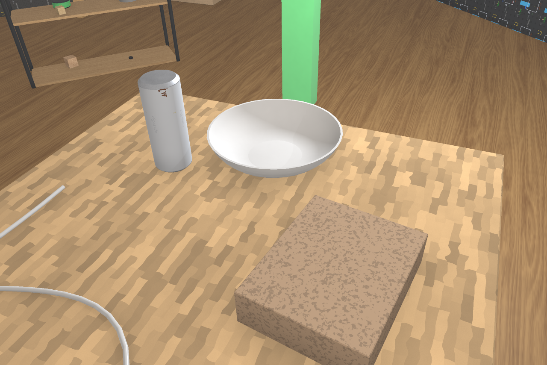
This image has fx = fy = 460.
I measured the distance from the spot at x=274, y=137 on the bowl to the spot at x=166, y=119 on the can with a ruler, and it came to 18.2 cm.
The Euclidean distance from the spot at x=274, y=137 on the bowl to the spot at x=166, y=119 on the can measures 18.2 cm.
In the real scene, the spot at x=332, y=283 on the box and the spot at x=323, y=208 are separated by 10.7 cm, point to point.
